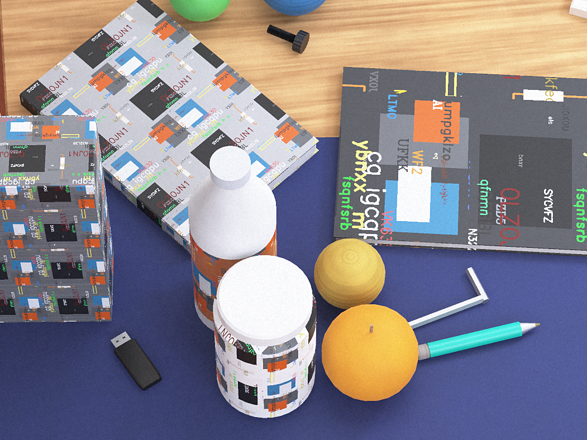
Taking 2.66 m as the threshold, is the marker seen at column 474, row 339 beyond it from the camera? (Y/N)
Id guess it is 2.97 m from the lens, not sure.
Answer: N
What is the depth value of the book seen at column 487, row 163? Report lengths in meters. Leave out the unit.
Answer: 1.94
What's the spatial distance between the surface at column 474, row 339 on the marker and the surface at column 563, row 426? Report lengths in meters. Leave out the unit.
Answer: 0.1
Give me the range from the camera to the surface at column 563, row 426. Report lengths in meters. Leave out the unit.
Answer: 1.83
